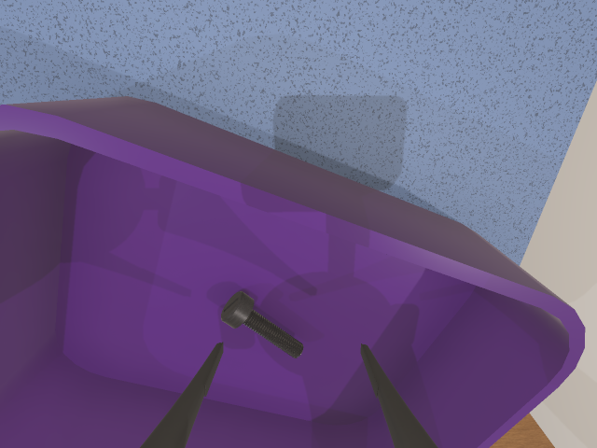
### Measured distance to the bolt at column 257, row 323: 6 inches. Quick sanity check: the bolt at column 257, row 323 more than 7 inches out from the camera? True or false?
false

